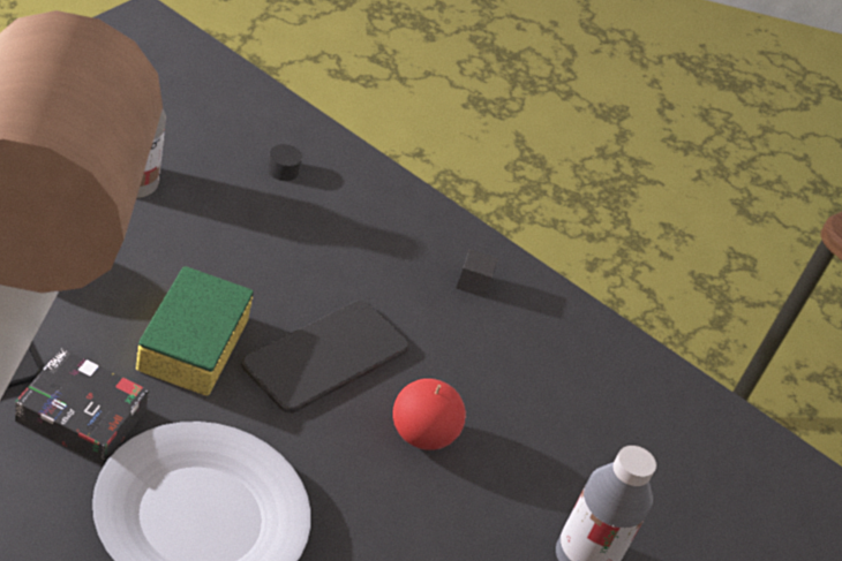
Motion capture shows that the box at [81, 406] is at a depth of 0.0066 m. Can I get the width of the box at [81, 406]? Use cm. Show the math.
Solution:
0.0066 m can't be right, so I'll go by the picture.
Distance ≈ 121.4 cm
Edges: (33, 381), (129, 429)
Size in pixels = √((129 − 33)² + (429 − 381)²) = 107 px
Focal length ≈ 1420 px
Physical size = distance × size in pixels ÷ focal length = 121.4 × 107 ÷ 1420 = 9.1 cm
